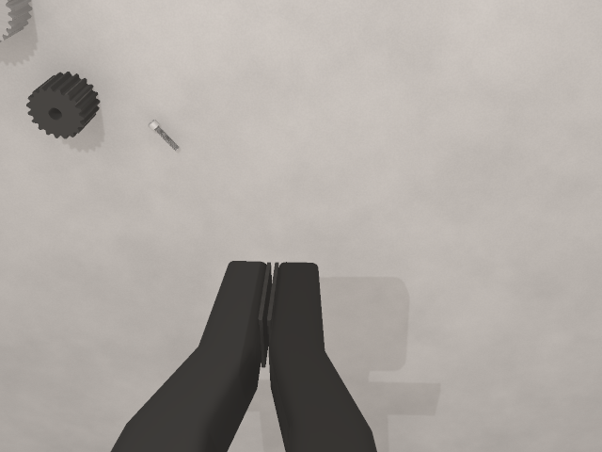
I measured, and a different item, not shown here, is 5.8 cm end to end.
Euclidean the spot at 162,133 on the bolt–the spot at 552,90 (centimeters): 18.3
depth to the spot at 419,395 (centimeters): 36.8
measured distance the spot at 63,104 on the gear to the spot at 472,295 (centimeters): 23.7
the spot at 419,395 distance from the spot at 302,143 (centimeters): 21
